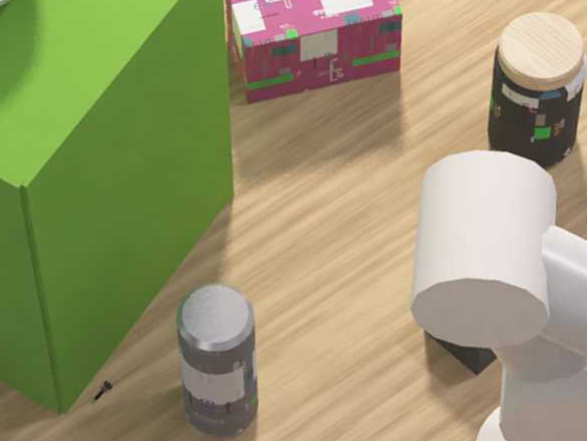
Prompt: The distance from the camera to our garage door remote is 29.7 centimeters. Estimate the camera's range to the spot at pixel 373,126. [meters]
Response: Roughly 2.03 m.

